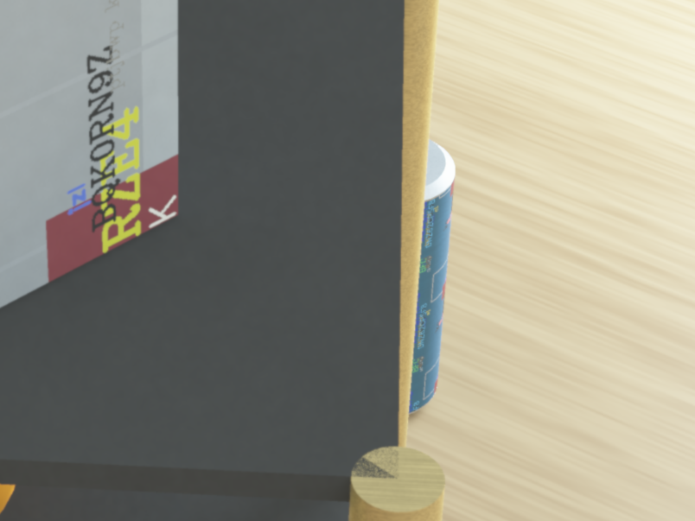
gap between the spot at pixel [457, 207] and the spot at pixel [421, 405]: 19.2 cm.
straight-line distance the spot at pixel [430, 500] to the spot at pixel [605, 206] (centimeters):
87.1
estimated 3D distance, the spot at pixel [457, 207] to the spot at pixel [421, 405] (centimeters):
19.2
